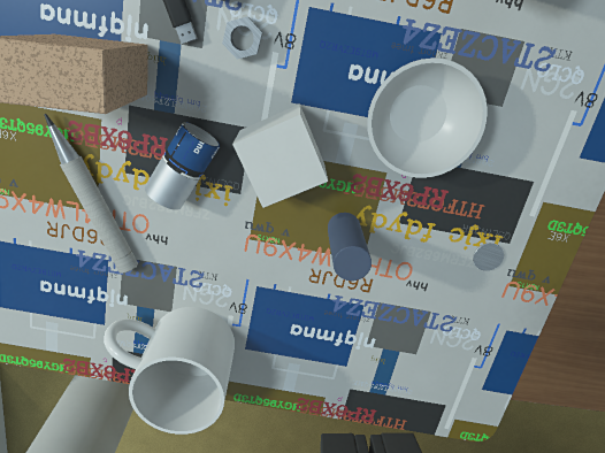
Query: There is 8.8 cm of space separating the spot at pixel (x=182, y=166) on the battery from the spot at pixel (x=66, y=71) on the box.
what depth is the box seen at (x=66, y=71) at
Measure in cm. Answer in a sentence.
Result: That's 24 cm.
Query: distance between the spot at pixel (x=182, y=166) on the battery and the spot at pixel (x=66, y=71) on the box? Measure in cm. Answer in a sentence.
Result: That's given as 8.8 cm.
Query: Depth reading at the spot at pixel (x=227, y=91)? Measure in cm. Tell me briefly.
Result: Depth: 32 cm.
